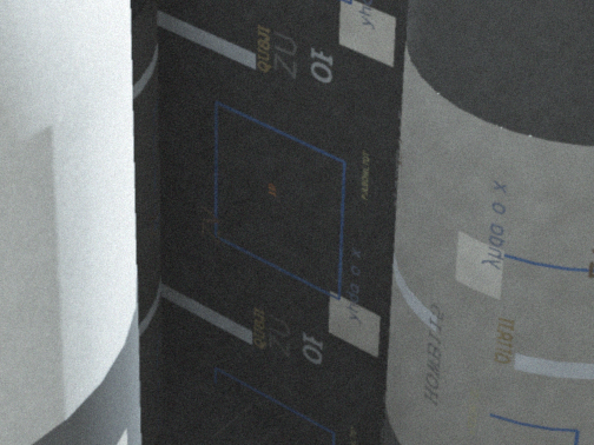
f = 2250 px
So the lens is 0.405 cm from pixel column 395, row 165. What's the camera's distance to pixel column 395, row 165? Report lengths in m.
About 0.405 m, going by the photo. Is 0.405 cm a typo?
